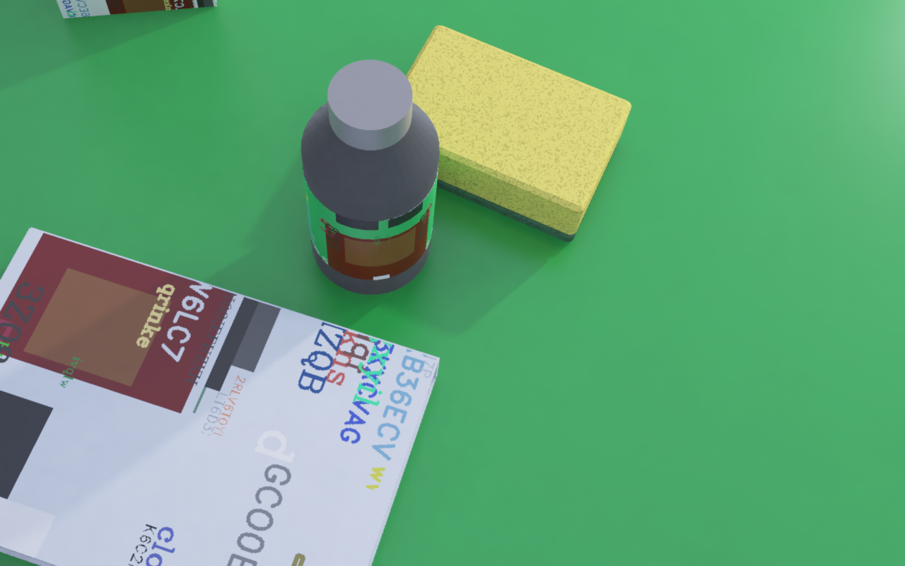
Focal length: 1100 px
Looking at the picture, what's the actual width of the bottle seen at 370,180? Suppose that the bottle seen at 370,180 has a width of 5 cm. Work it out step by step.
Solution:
Physical span = 5.0 cm (your figure)
Answer: 5.0 cm
